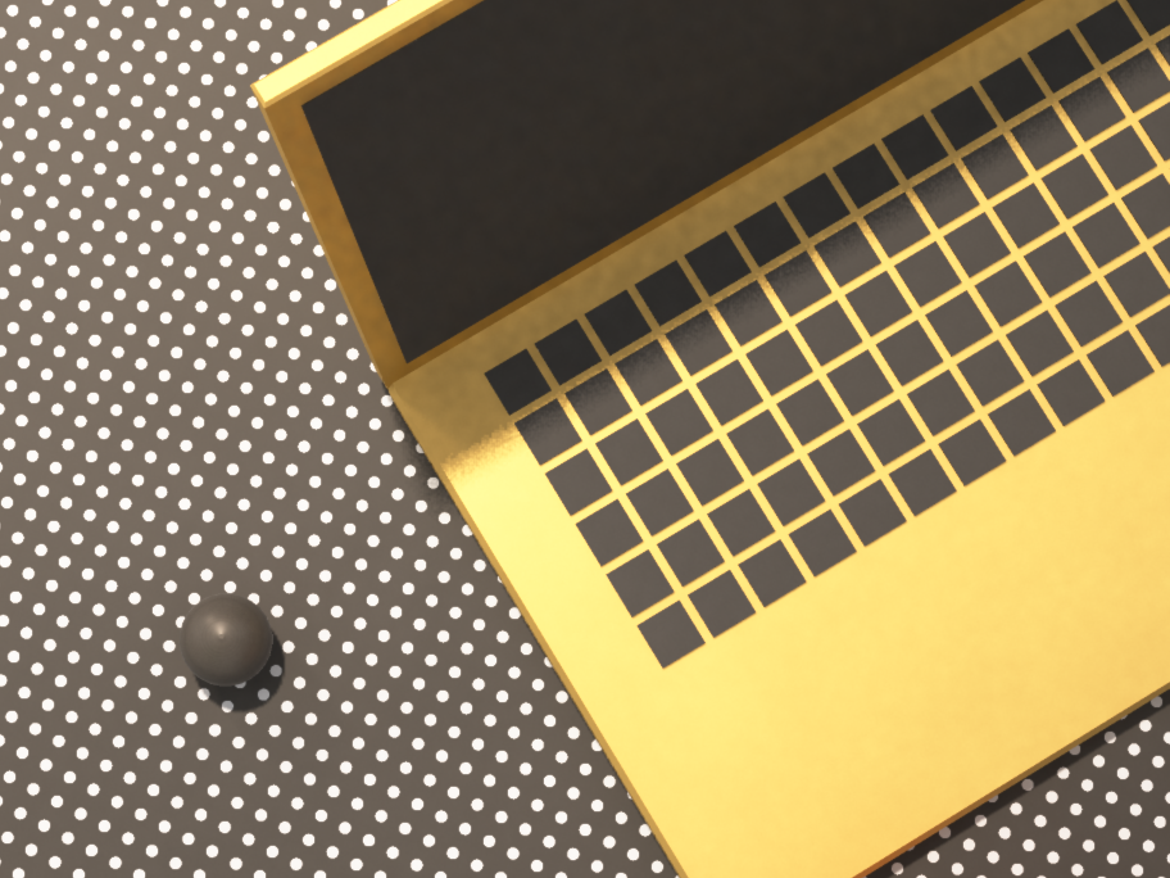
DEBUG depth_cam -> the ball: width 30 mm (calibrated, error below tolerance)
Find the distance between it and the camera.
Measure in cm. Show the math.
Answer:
Actual size = 3.0 cm (your figure)
Opposite edges: (180, 639), (271, 639)
Apparent size = 271 - 180 = 91 px
Focal length ≈ 2650 px
Distance = focal length × actual size / apparent size = 2650 × 3.0 / 91 = 87.4 cm
